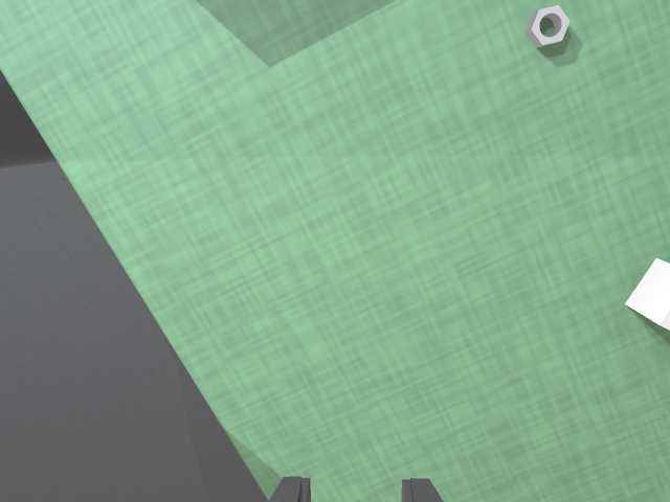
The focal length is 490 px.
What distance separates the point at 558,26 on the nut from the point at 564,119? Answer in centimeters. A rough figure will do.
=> 4 cm
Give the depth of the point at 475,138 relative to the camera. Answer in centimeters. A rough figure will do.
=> 25 cm
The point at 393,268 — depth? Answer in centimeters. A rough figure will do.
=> 27 cm
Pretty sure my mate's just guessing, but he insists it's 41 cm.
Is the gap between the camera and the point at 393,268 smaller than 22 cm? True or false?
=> false
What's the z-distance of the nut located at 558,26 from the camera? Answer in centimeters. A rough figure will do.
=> 24 cm
